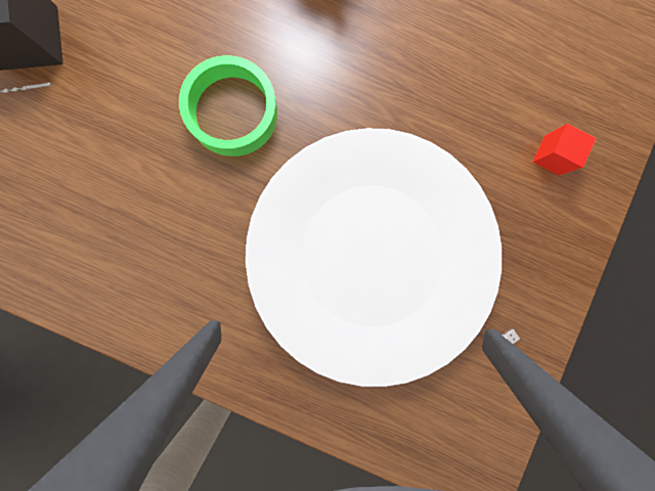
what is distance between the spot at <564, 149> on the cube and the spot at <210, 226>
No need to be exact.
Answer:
0.36 m.
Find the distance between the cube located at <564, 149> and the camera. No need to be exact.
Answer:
0.33 m.
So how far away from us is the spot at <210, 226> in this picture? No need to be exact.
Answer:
0.35 m.
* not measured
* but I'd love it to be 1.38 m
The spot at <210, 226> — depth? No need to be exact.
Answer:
0.35 m.
